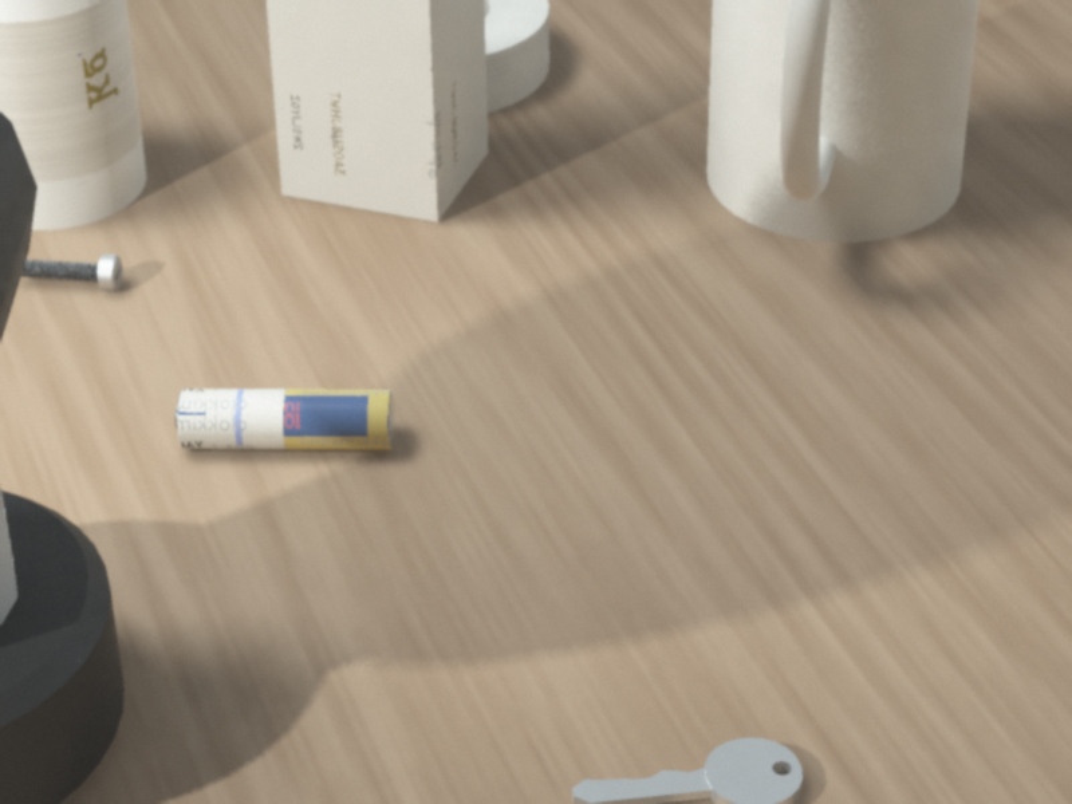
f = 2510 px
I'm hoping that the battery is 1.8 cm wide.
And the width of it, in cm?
Around 1.4 cm
